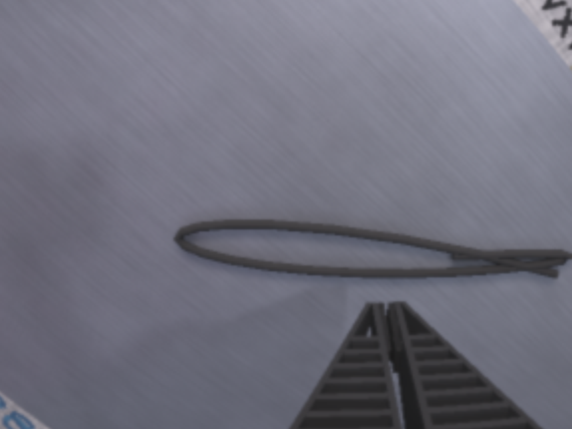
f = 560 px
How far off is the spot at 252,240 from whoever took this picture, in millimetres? 188 mm
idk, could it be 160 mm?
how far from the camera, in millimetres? 188 mm
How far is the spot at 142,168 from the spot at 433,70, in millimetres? 97 mm
